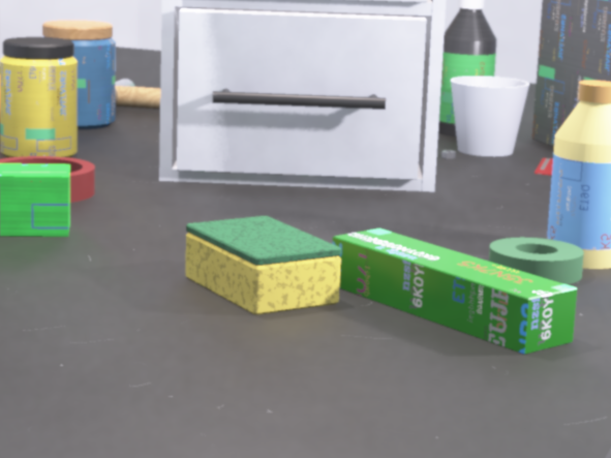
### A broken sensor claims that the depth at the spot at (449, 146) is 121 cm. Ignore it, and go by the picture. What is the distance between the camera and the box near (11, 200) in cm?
In camera coordinates, the box near (11, 200) has a depth of 118.7 cm.

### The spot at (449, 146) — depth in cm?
Along the camera's viewing axis, the spot at (449, 146) is 165.8 cm out.

